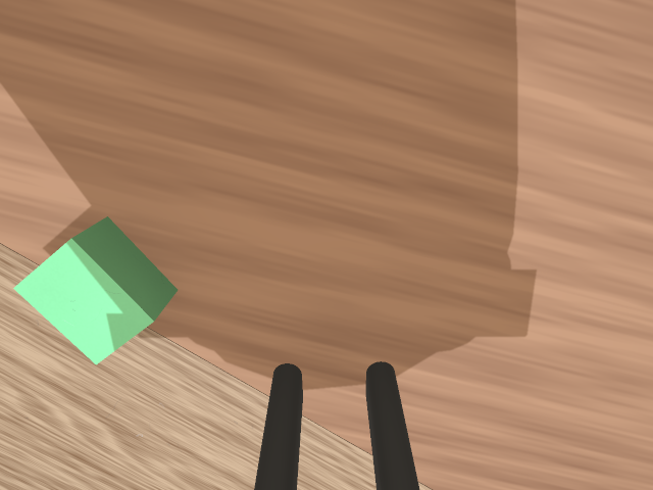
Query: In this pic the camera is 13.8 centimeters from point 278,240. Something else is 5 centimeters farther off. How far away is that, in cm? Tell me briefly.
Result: That would be 18.8 centimeters.
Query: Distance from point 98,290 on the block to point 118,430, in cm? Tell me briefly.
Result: It comes to 6.8 centimeters.
